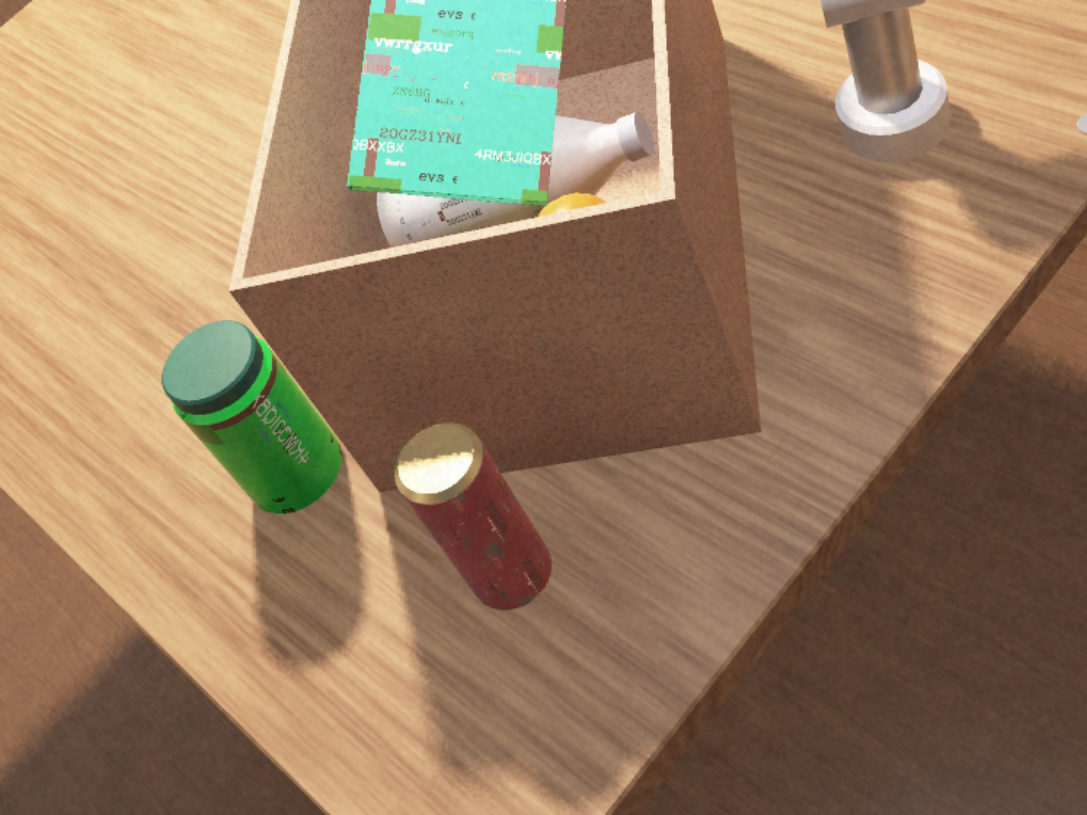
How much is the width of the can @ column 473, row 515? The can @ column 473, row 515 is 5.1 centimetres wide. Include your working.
True size ≈ 5.1 cm, as given
Answer: 5.1 cm
